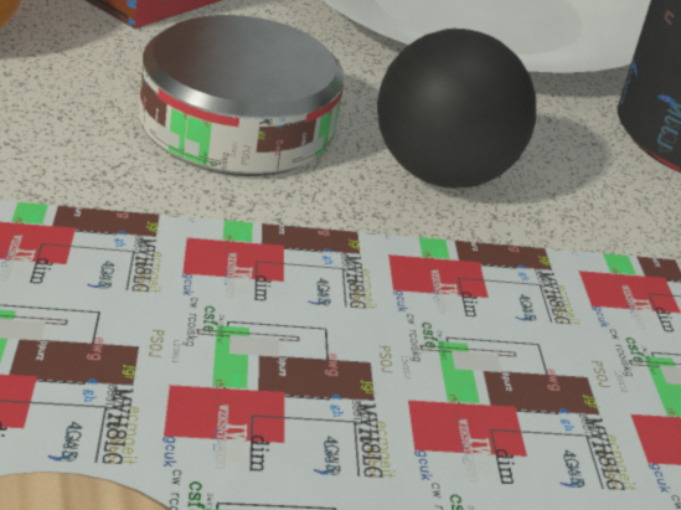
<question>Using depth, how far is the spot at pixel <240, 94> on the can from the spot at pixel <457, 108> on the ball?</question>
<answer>3.4 inches</answer>
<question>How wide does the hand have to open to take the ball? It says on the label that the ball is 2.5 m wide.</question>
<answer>It looks closer to 2.5 inches, so I'd double-check that 2.5 m.</answer>
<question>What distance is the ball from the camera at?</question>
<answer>17.2 inches</answer>
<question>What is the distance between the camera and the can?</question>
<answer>17.5 inches</answer>
